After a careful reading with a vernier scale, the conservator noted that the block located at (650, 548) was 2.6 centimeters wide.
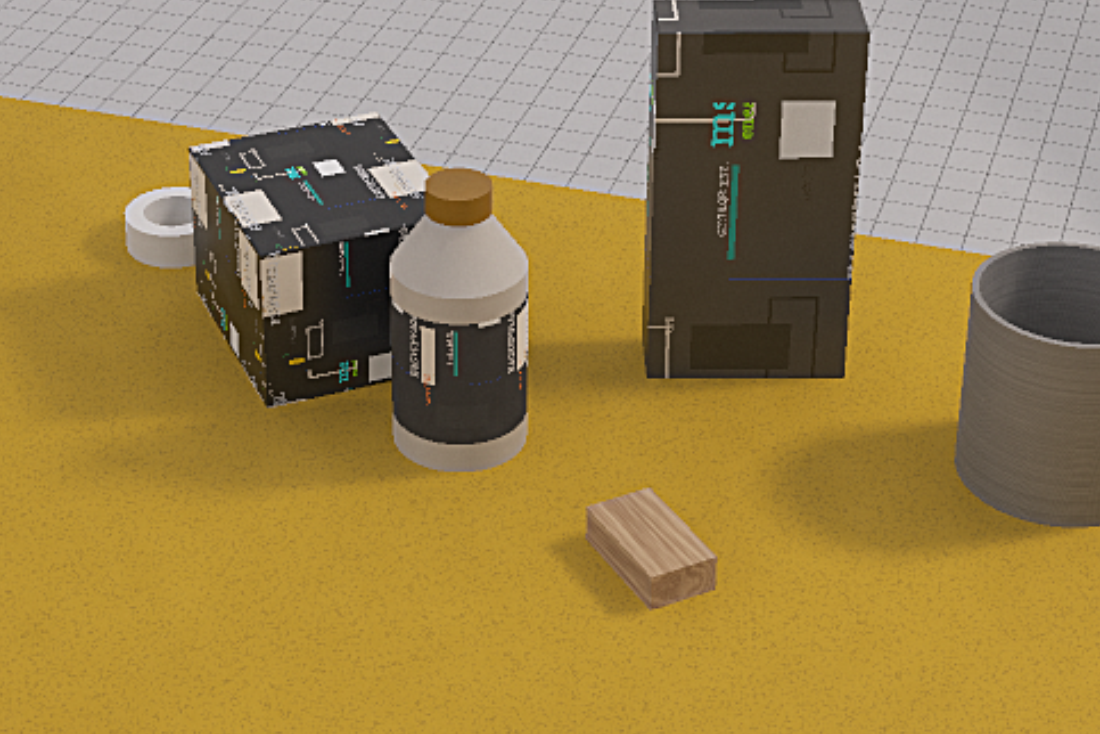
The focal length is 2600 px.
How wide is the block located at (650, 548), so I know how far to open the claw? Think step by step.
Physical span = 2.6 cm, as given
There's nothing to calculate: the width is 2.6 cm.
